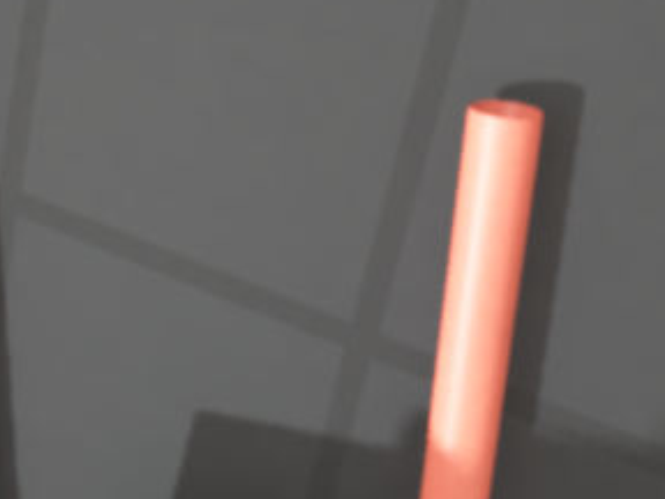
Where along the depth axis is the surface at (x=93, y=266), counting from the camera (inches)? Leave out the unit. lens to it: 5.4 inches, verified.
5.4
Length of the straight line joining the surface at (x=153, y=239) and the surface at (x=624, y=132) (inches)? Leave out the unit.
2
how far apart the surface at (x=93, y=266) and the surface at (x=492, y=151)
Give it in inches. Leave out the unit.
2
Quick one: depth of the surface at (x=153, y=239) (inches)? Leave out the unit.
5.2
